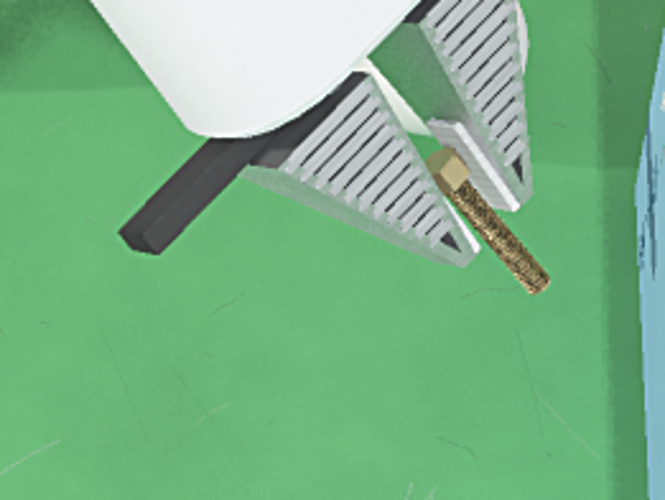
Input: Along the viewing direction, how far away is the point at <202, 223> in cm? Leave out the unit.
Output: 102.6
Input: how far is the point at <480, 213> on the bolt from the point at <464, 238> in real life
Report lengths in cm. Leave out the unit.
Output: 0.9
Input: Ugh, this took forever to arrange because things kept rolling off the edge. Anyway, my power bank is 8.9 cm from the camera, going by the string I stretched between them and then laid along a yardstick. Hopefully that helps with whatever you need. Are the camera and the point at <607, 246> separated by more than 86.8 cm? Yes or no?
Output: Yes.
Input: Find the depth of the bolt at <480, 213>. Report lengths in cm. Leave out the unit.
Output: 76.2
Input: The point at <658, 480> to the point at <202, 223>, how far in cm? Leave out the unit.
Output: 15.8
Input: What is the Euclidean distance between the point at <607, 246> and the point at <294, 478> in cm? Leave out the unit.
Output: 11.9
